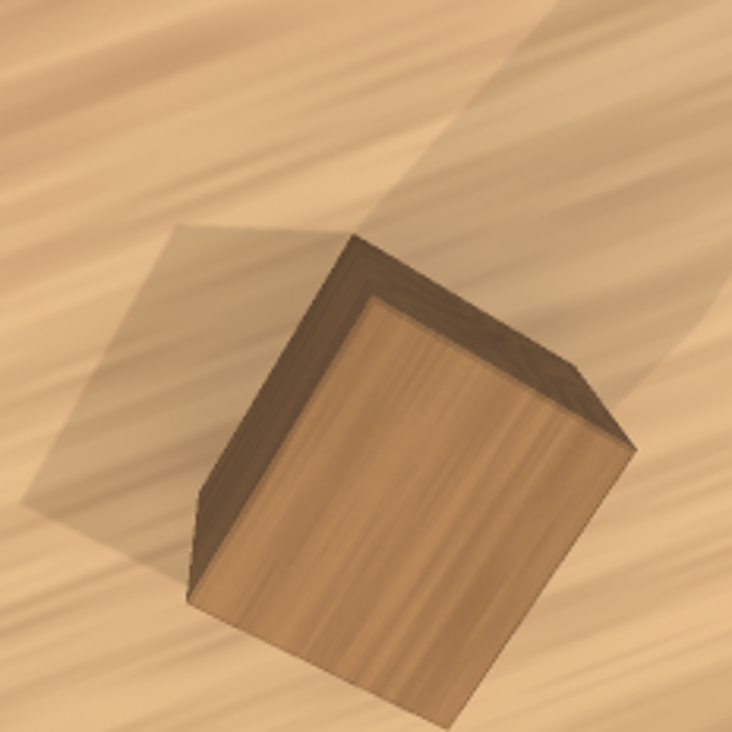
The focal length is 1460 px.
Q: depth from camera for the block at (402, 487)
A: 18.3 cm
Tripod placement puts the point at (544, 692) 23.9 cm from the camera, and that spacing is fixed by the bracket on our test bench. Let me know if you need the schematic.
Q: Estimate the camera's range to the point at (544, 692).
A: 23.9 cm
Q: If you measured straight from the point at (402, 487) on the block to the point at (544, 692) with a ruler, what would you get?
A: 7.3 cm
